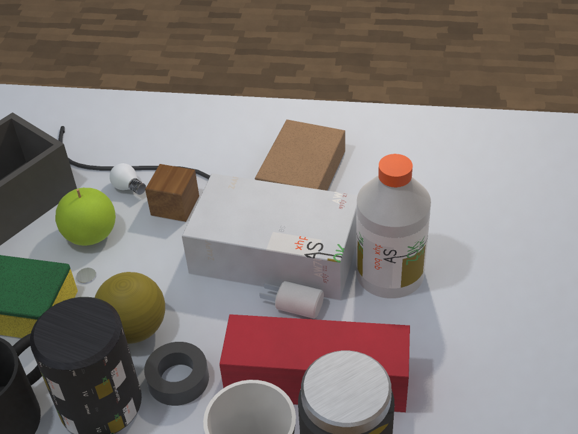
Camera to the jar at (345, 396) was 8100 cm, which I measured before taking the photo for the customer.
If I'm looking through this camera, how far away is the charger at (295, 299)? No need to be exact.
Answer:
85 cm
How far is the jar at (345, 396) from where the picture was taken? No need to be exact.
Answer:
It looks closer to 62 cm, so I'd double-check that 8100 cm.
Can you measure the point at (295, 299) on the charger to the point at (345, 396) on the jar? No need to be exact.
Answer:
24 cm
